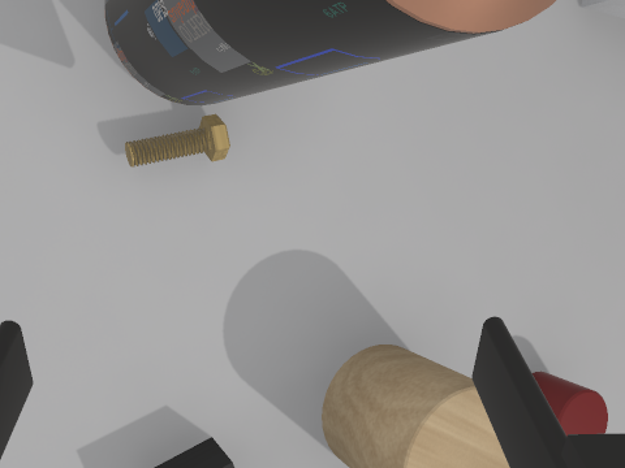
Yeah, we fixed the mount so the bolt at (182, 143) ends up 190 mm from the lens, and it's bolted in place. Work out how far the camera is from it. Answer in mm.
190 mm

